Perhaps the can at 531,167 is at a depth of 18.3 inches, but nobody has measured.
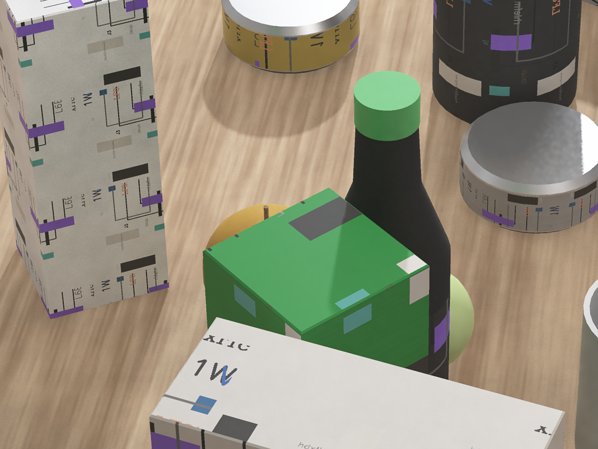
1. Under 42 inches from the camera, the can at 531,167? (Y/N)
N
